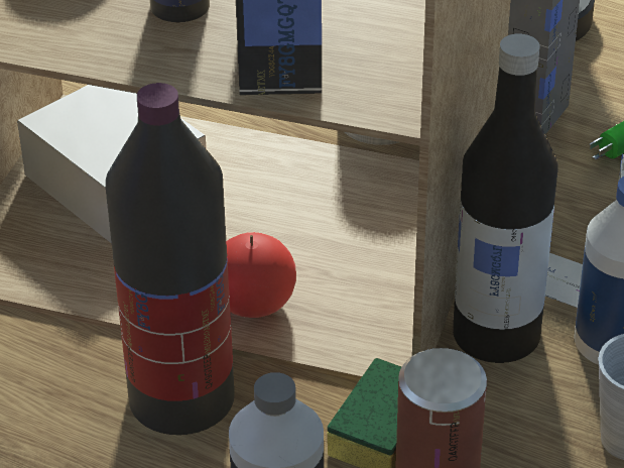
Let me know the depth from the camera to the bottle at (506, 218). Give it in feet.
4.7
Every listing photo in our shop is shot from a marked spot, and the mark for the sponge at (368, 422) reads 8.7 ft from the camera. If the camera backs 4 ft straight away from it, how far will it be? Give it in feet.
12.7
